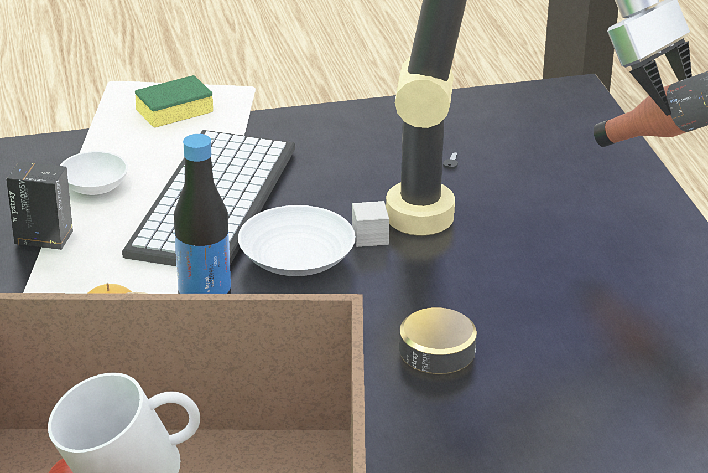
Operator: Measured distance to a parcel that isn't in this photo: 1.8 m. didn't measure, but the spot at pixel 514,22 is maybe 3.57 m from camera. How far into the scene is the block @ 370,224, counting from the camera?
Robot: 2.03 m
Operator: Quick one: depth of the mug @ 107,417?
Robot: 1.56 m
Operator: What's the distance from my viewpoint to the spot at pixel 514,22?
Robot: 4.23 m
